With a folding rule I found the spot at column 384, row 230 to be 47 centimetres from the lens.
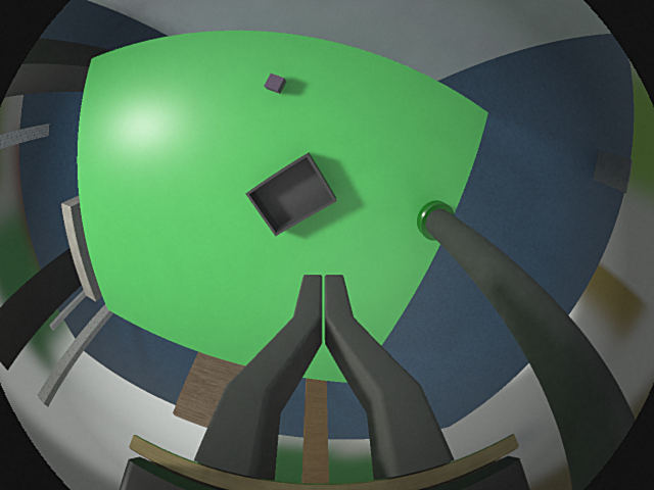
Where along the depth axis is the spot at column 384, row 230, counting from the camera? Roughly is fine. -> That's given as 47 centimetres.
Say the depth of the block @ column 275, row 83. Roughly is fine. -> The depth is 31 centimetres.
